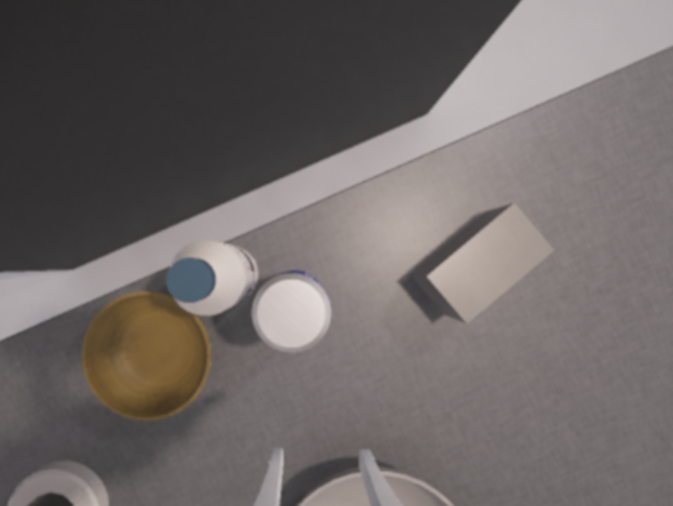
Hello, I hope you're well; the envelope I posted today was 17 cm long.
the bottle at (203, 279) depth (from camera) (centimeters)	25
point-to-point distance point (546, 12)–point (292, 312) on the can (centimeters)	130
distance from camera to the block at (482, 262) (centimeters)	35
